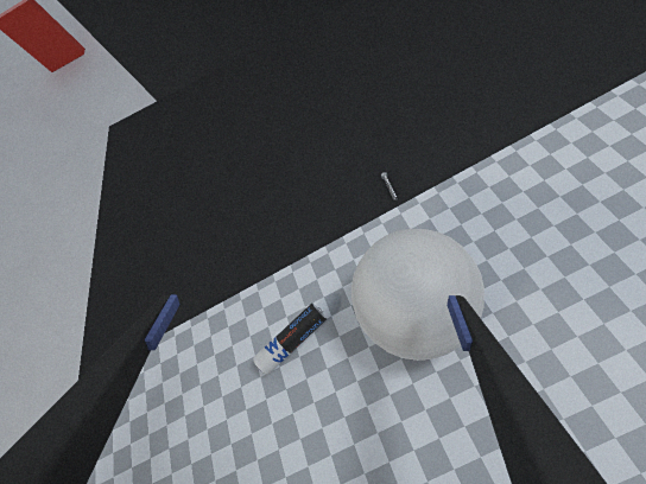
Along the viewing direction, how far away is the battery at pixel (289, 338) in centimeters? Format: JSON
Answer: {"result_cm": 22.8}
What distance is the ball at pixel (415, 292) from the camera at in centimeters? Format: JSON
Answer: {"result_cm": 15.9}
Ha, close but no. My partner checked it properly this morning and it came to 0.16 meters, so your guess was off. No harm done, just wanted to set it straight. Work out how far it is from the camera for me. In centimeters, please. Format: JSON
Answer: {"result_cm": 16}
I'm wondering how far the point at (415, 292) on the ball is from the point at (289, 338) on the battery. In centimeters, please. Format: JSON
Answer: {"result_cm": 10}
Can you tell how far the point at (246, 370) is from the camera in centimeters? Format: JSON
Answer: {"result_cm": 24.7}
